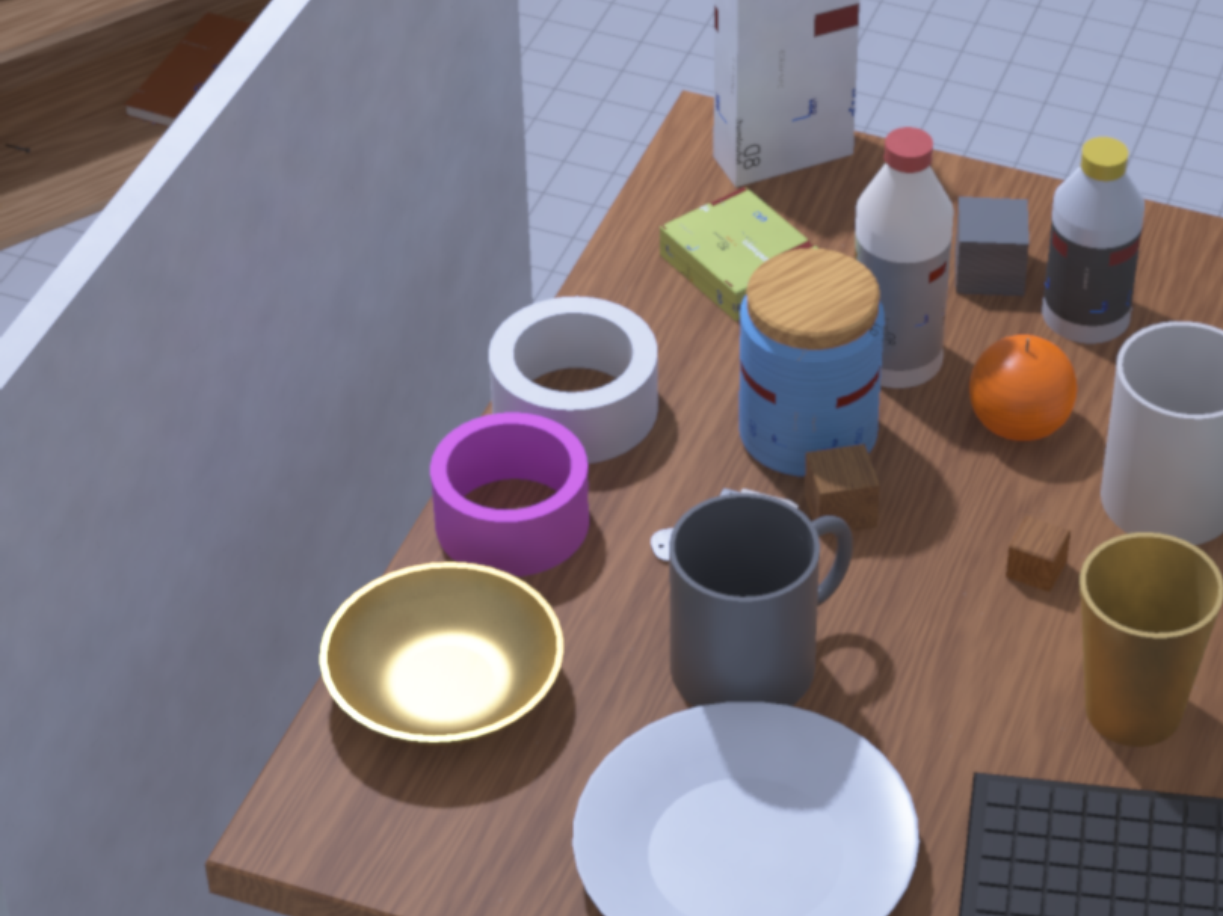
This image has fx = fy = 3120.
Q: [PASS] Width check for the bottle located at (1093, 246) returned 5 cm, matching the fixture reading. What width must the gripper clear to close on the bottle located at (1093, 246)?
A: 5 cm
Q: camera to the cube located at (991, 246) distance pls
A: about 183 cm
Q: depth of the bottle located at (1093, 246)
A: about 178 cm
